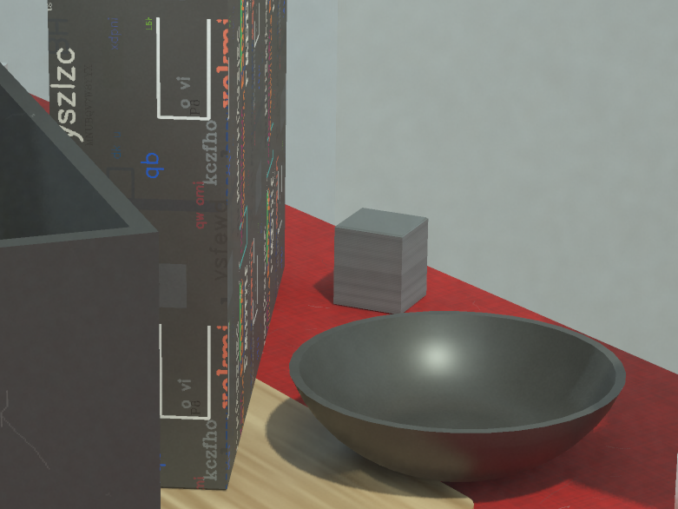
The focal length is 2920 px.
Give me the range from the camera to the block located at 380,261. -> Approximately 1004 millimeters.
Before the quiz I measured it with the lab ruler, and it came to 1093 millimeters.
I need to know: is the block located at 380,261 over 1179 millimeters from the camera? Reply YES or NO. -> NO
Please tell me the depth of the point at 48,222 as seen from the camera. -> The camera is 858 millimeters from the point at 48,222.
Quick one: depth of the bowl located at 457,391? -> That's 997 millimeters.
